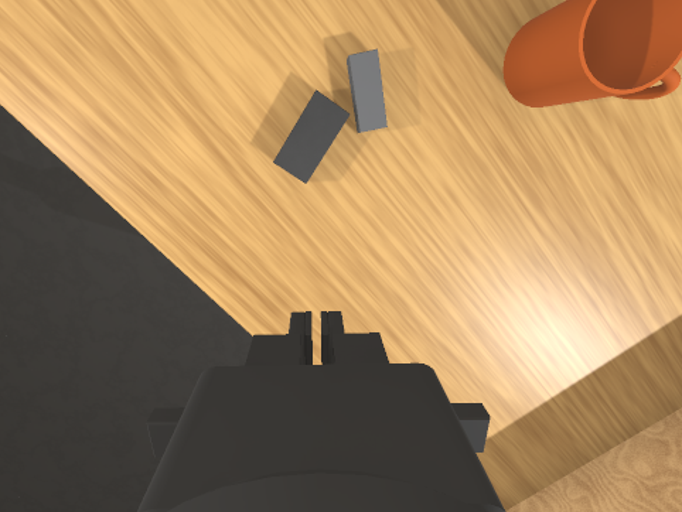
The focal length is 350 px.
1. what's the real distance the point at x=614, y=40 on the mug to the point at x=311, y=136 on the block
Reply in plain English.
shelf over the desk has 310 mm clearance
Just about 276 mm.
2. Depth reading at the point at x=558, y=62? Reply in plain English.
Roughly 285 mm.
